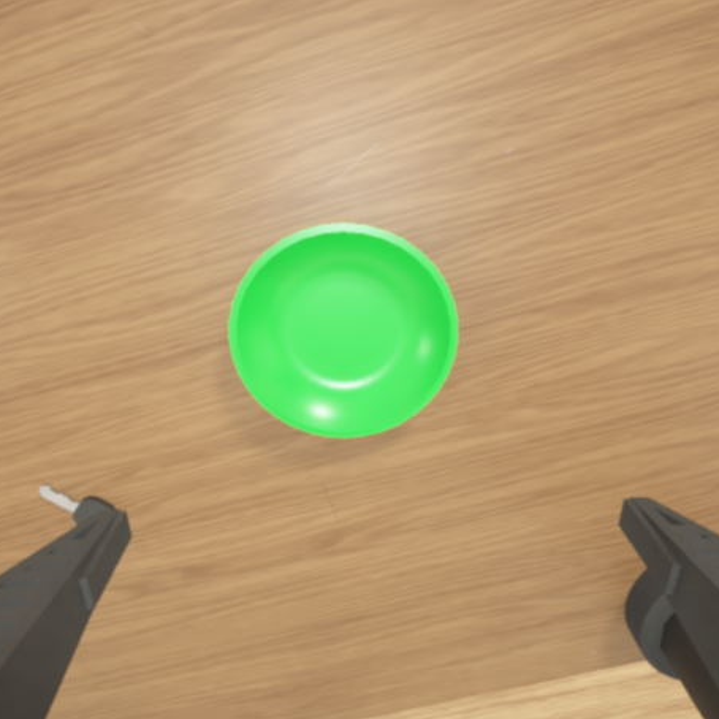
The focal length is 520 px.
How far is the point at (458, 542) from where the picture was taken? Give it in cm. Looks like 28.6 centimeters.
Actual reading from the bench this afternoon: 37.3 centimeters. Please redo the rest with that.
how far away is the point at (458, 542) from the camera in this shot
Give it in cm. It's 37.3 centimeters.
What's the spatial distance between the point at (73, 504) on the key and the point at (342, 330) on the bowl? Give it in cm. 21.7 centimeters
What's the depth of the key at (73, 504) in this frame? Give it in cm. The camera is 34.8 centimeters from the key at (73, 504).
